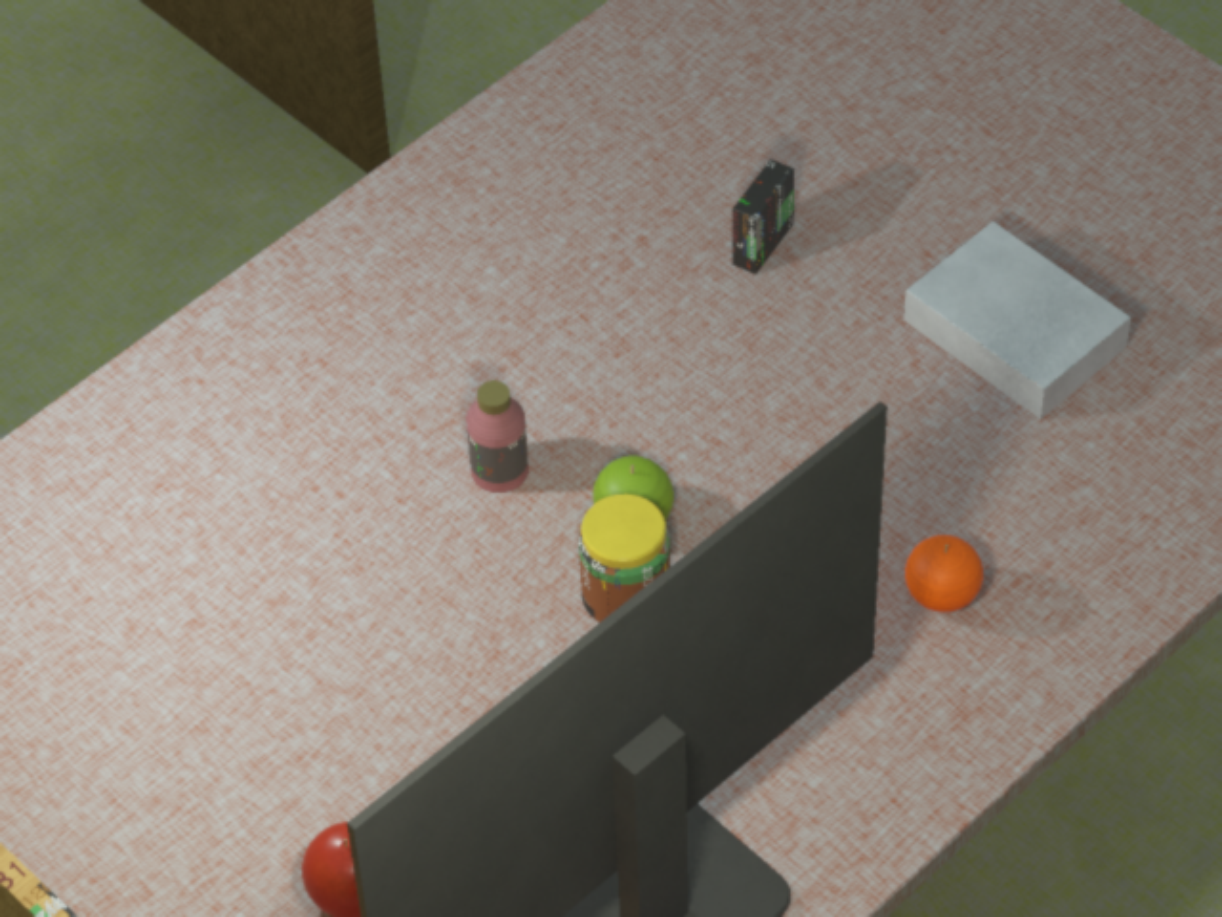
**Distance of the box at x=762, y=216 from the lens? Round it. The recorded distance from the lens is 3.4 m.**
3.4 m.

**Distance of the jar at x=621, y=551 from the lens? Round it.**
It's 3.1 m away.

